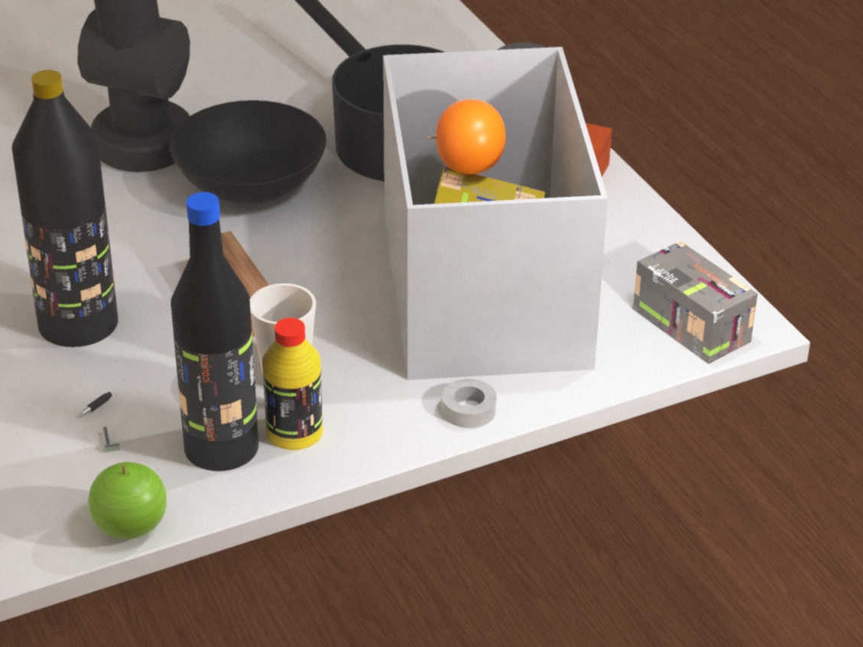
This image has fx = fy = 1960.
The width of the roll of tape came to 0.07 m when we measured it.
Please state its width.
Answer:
0.07 m
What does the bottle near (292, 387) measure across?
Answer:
About 0.07 m
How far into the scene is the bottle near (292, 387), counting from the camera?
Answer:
About 2.42 m
